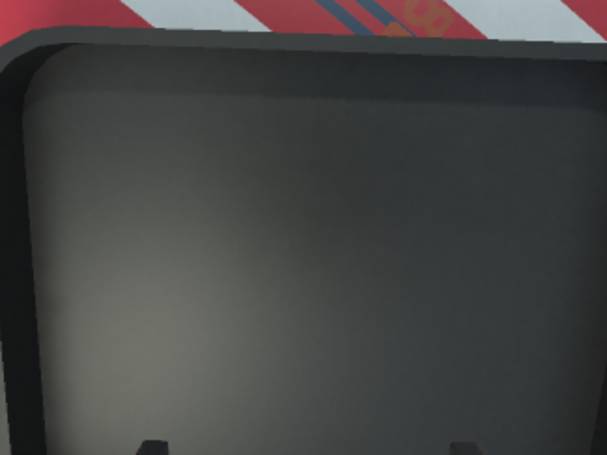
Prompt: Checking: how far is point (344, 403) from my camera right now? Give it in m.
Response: 0.236 meters

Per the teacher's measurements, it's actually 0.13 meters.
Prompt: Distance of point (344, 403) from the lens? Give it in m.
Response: 0.13 meters

